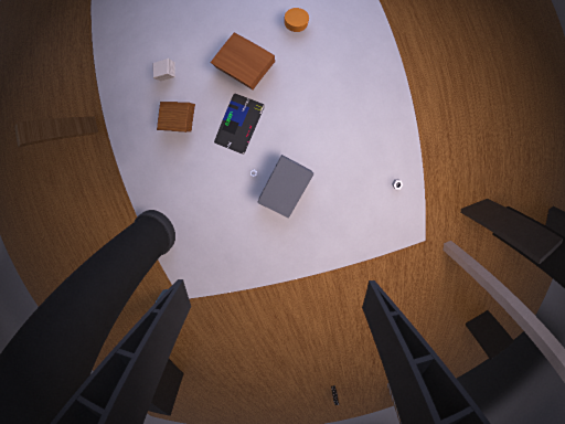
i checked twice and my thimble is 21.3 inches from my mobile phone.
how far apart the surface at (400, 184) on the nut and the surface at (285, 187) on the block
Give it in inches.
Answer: 8 inches.
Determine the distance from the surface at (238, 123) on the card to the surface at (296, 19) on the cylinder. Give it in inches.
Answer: 7.5 inches.
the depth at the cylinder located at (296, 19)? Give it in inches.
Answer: 9.8 inches.
